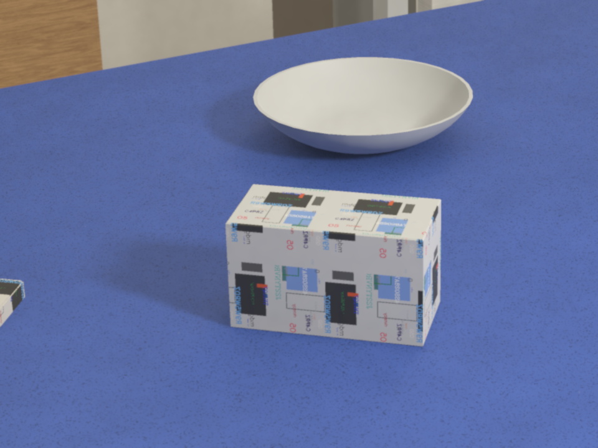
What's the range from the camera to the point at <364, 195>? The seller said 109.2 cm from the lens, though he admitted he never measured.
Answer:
Roughly 107 cm.
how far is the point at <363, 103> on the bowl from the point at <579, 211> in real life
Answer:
They're about 26.8 cm apart.
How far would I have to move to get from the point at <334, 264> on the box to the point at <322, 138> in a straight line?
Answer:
It's about 27.1 cm.
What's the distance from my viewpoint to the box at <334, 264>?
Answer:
Its depth is about 103.1 cm.
